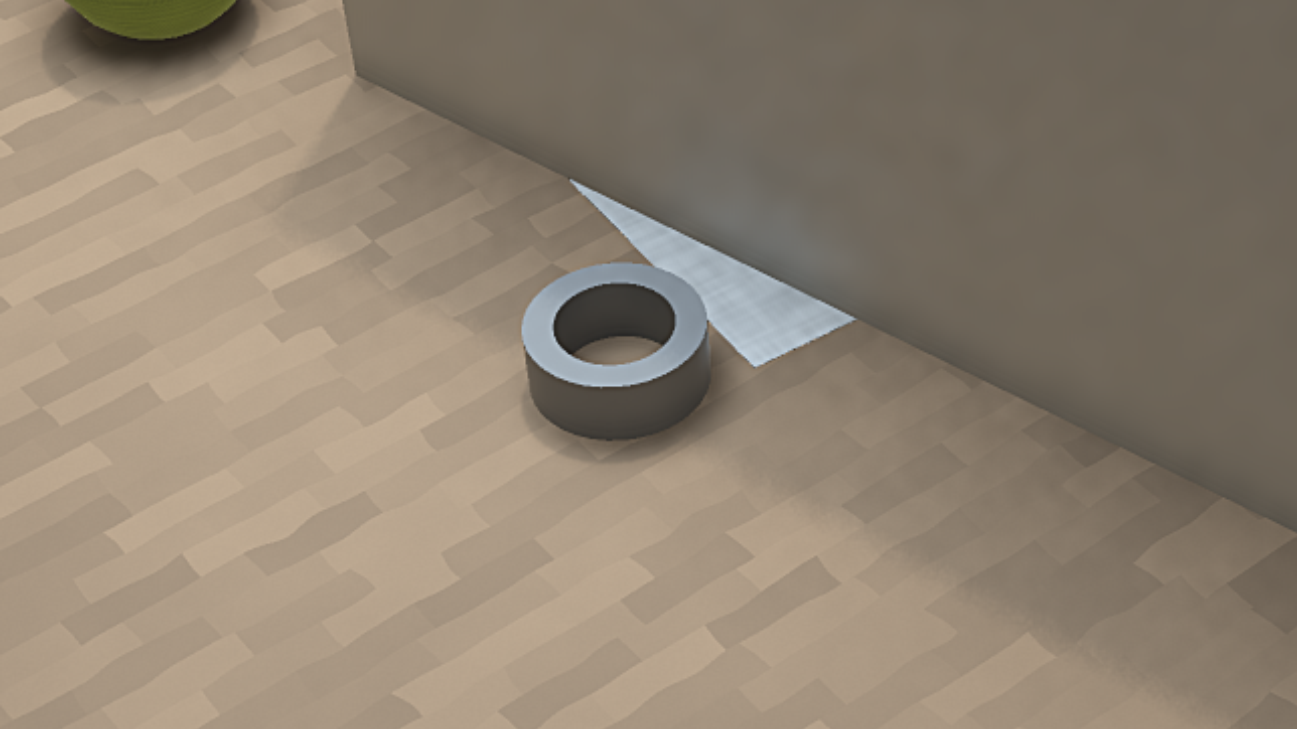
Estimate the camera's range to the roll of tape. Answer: ~68 cm
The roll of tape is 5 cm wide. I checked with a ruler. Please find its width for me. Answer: 5 cm
